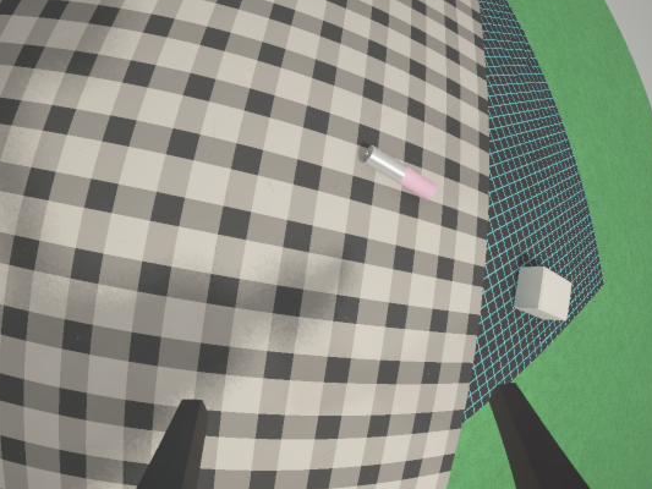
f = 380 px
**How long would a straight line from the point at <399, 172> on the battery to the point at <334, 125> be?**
42 mm

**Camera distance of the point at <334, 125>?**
190 mm

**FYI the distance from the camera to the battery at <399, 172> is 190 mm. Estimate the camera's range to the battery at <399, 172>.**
190 mm

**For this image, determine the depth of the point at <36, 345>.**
121 mm

